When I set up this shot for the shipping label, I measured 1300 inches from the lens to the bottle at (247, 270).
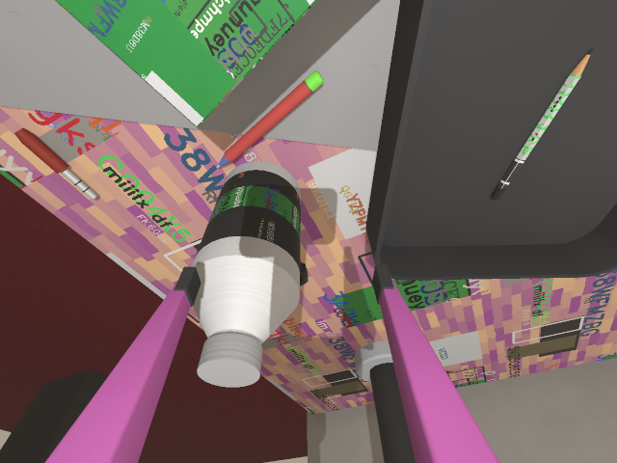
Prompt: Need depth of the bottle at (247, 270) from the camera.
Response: I think there's been a mix-up: it looks like 6.1 inches, not 1300 inches.

